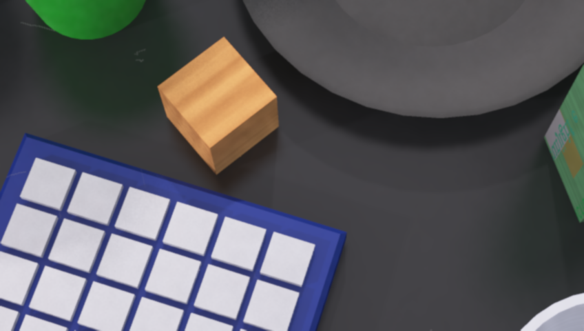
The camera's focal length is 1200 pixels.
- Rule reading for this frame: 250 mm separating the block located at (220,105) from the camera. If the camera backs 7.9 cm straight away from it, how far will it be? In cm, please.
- 32.9 cm
